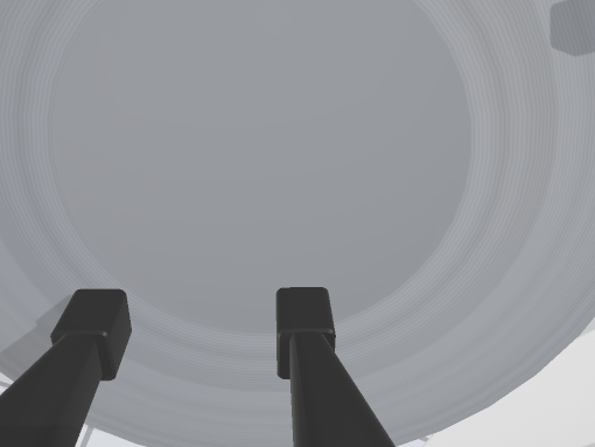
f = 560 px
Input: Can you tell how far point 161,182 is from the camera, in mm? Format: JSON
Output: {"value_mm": 177}
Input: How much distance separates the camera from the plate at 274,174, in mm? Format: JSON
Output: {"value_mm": 176}
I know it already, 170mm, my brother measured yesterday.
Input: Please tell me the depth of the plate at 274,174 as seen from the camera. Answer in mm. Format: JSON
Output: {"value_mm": 170}
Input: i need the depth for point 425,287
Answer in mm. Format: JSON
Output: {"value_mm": 188}
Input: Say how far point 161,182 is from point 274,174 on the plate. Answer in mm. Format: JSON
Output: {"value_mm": 35}
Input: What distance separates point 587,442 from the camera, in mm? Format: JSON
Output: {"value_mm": 234}
